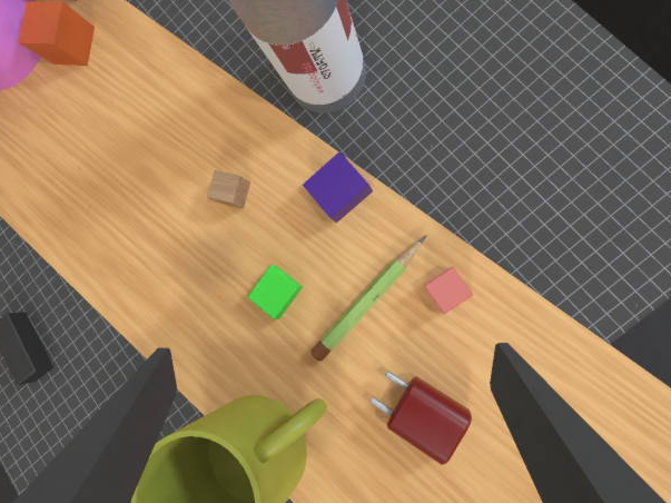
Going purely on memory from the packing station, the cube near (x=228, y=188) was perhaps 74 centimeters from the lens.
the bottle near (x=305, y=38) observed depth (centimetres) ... 22.9
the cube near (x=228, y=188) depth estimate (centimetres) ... 30.9
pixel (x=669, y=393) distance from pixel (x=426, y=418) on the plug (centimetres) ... 13.9
